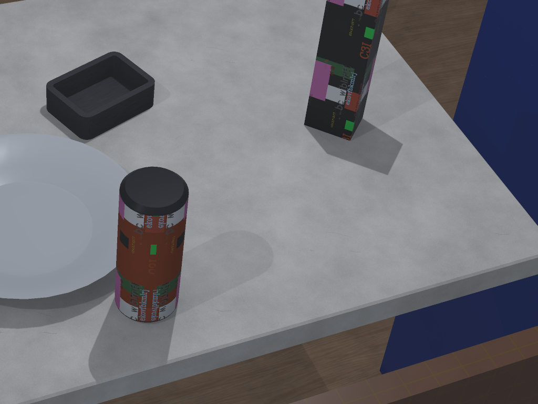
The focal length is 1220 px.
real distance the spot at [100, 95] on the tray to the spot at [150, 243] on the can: 0.307 metres.
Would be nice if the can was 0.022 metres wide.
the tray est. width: 0.099 metres.
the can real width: 0.052 metres.
